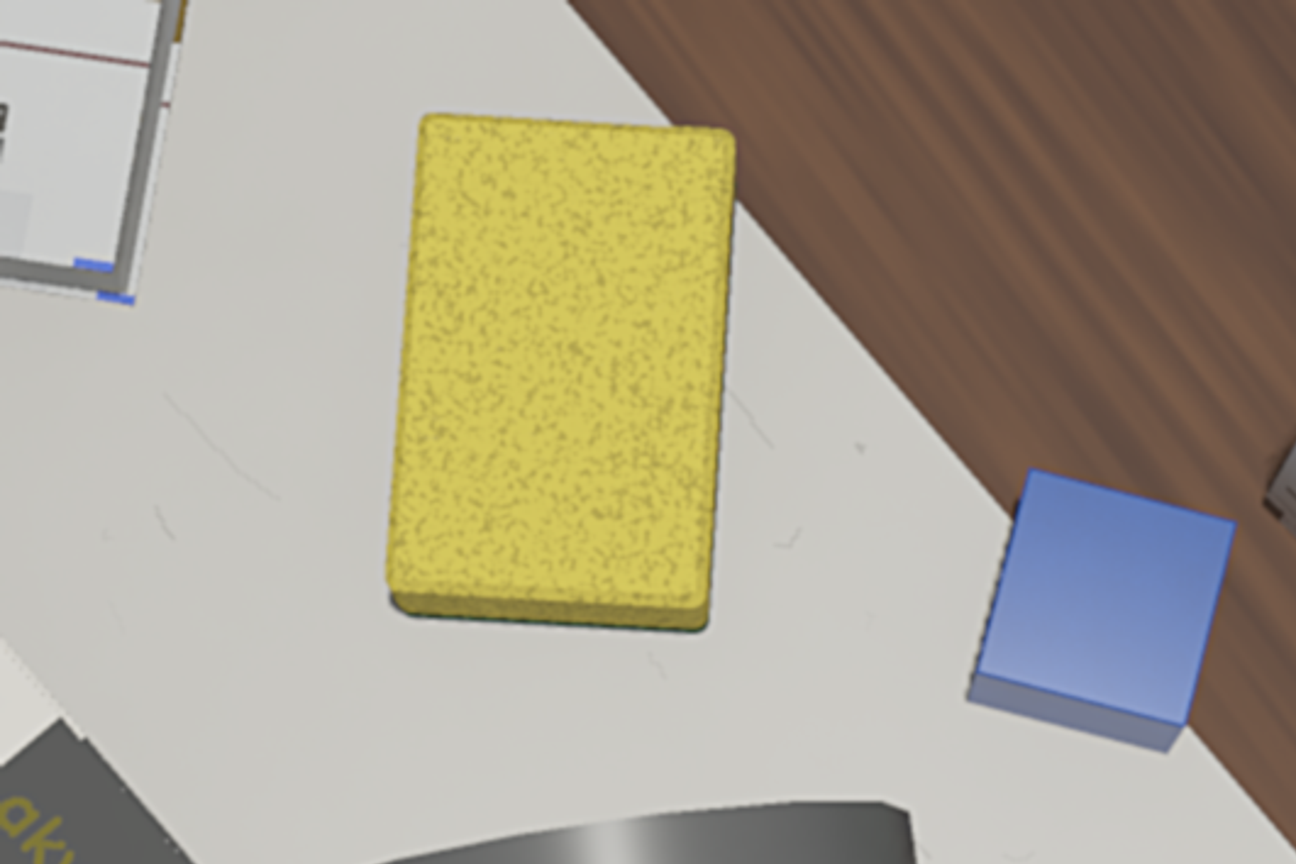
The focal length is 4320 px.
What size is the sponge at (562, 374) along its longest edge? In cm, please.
Around 9.2 centimetres long.

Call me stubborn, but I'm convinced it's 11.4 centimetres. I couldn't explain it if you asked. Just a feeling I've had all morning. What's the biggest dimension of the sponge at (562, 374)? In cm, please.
Approximately 9.2 centimetres.

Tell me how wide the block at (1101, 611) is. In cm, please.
About 3.8 centimetres.

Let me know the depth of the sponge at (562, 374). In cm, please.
78.3 centimetres or so.

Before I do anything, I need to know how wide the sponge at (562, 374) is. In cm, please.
I'd put it at 5.8 centimetres.

